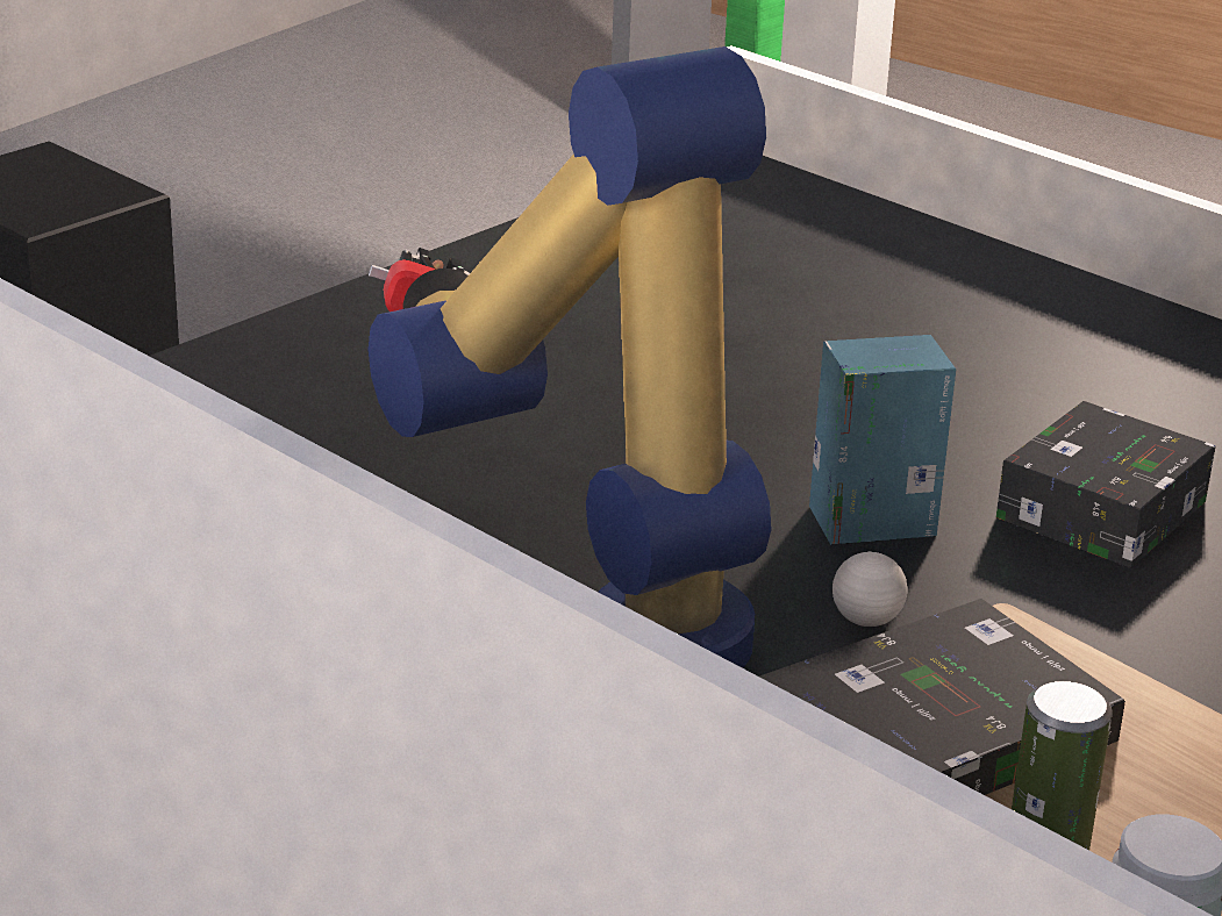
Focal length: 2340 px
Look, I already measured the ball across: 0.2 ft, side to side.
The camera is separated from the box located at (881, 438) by 6.6 ft.
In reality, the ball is 0.2 ft wide.
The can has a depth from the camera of 5.2 ft.
